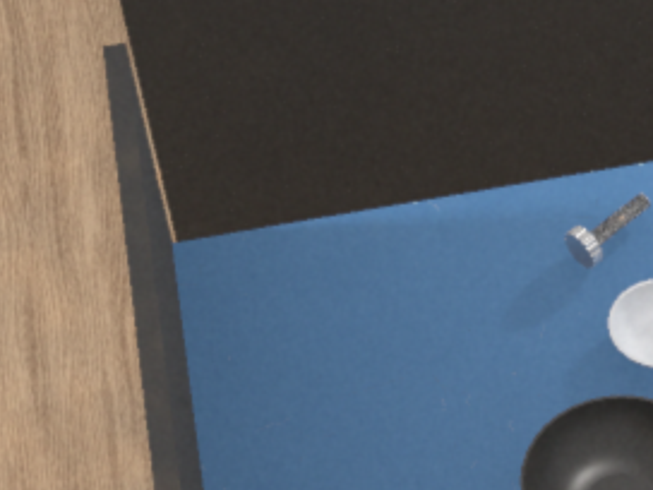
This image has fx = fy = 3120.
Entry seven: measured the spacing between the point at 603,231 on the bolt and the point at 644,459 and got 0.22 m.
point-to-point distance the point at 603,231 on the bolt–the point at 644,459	0.22 m.
